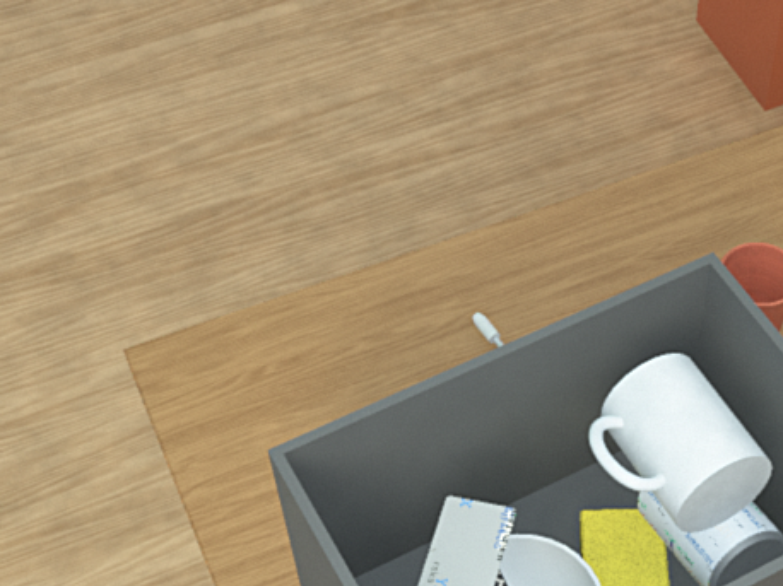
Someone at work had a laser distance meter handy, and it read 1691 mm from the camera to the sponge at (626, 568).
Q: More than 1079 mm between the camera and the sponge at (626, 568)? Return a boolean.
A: True
